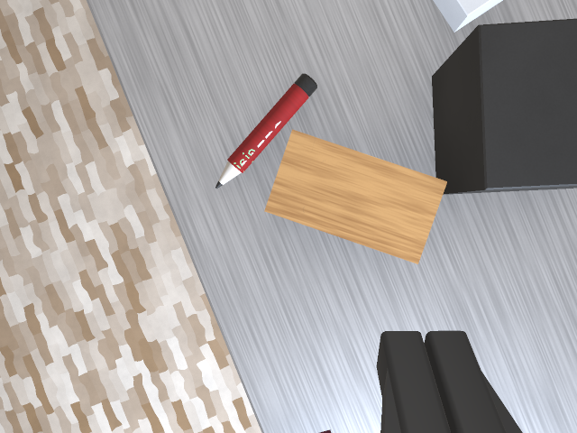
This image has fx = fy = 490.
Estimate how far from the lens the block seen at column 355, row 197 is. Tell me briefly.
Depth: 252 millimeters.
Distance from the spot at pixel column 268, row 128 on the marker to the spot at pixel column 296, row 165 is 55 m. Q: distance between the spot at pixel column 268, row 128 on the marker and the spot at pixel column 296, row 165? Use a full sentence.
Roughly 55 millimeters. The 55 m figure must have the wrong number or unit.
